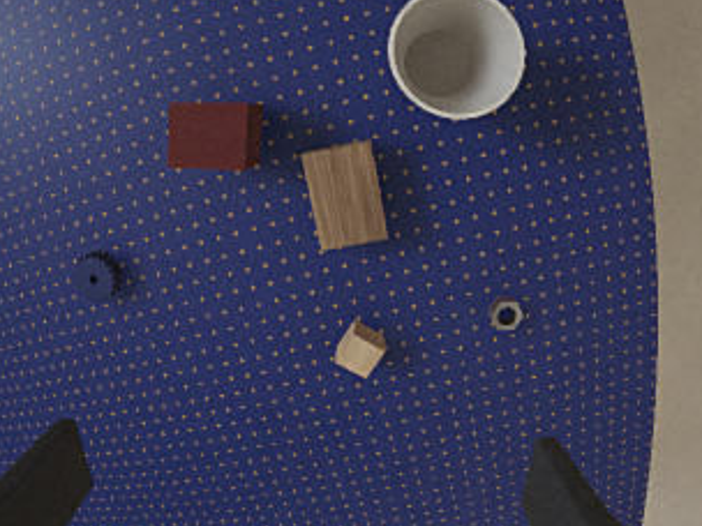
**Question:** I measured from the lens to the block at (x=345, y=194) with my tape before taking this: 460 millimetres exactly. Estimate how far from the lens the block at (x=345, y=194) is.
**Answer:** 460 millimetres

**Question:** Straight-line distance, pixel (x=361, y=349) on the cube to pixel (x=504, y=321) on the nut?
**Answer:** 157 millimetres

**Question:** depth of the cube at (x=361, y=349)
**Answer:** 508 millimetres

